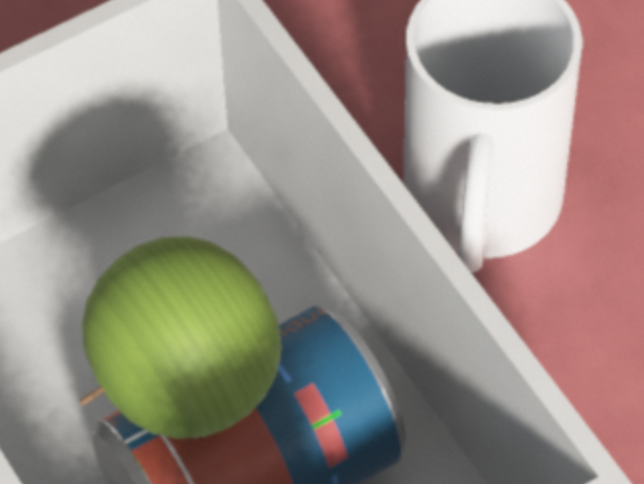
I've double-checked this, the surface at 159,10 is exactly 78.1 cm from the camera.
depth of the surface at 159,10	78.1 cm
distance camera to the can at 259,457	73.1 cm
